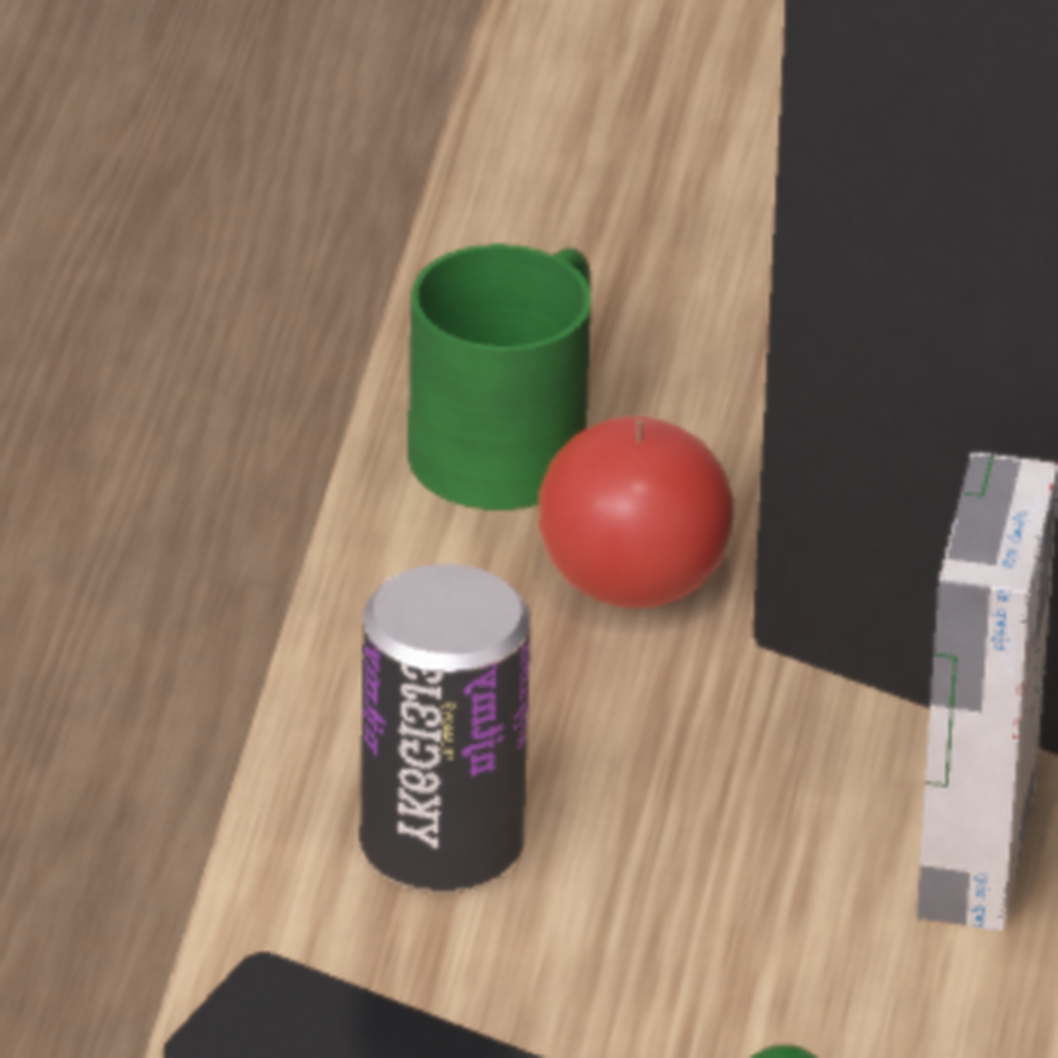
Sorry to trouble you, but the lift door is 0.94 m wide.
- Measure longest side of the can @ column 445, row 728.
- Around 0.13 m
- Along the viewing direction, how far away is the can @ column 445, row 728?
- Around 3.46 m
